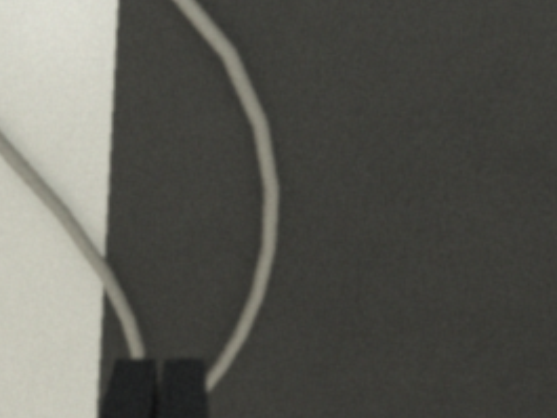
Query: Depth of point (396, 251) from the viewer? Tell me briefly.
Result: 28.3cm or so.
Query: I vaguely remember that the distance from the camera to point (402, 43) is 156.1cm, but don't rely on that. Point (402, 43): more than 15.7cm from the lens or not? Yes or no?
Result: Yes.
